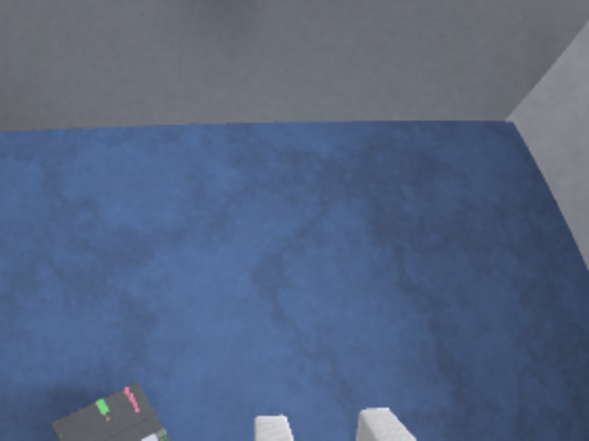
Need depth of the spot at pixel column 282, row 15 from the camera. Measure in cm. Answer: 215.3 centimeters
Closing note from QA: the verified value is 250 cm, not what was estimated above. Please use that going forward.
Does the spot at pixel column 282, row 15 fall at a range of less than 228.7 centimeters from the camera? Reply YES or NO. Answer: NO
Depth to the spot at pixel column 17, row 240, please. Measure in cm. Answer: 48.8 centimeters
